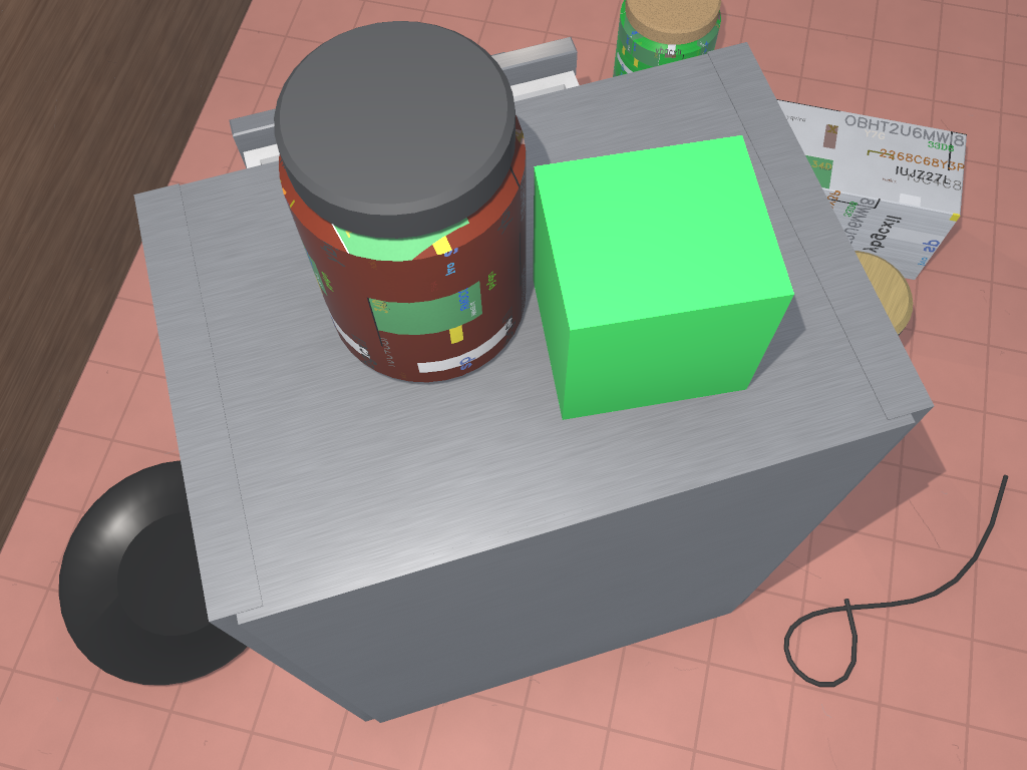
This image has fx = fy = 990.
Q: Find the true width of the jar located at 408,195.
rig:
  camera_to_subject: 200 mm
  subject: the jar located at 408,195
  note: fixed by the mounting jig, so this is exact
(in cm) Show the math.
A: Depth ≈ 20.0 cm (from the question)
Edges: (298, 229), (525, 172)
Span in pixels = √((525 − 298)² + (229 − 172)²) = 234 px
Real span = depth × span in pixels / focal length = 20.0 × 234 / 990 = 4.7 cm
